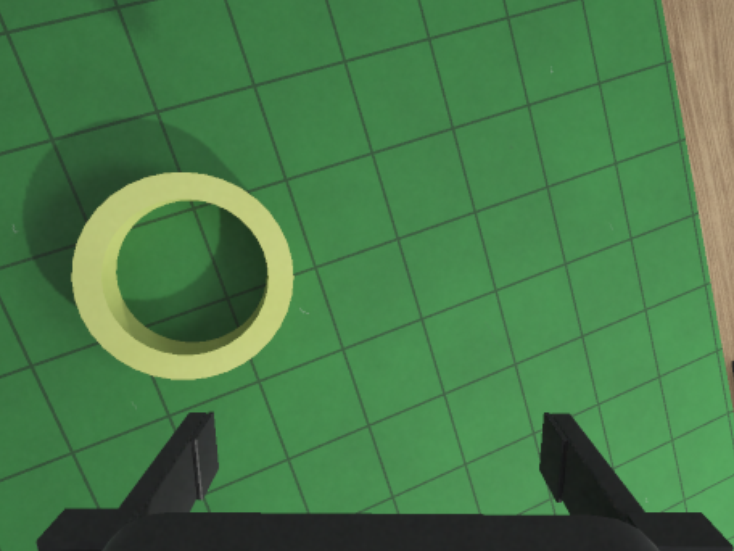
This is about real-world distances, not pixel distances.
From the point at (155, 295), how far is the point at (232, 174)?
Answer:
7.5 centimetres
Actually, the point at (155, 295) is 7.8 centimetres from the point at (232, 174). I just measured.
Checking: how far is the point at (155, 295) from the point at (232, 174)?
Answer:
7.8 centimetres
